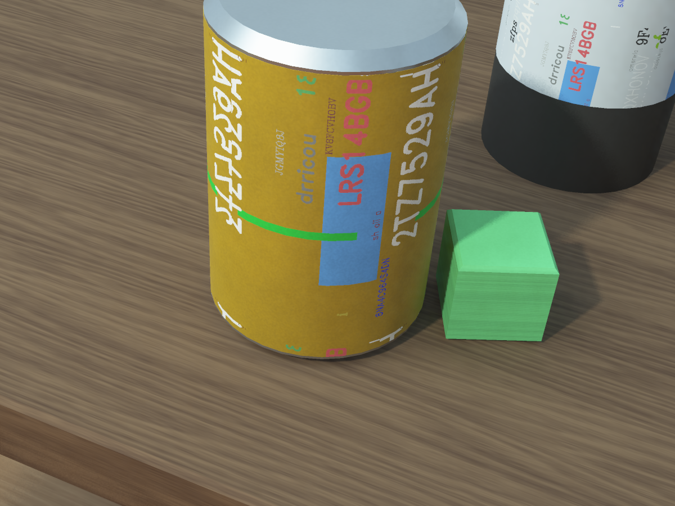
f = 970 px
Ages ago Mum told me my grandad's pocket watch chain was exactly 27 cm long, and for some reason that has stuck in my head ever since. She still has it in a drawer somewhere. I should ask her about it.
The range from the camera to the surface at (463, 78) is 46 cm.
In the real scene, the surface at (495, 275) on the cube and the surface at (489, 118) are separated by 12 cm, point to point.
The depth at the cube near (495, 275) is 30 cm.
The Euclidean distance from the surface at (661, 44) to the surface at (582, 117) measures 4 cm.
